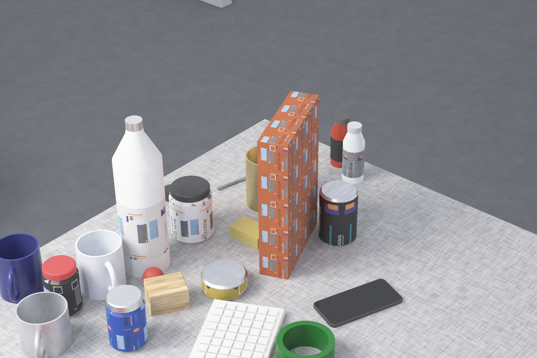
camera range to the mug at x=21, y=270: 1.84 meters
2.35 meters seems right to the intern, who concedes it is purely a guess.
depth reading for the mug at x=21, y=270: 1.84 meters
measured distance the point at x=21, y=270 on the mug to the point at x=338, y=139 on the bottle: 0.73 meters
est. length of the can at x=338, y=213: 0.13 meters
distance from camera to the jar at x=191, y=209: 1.98 meters
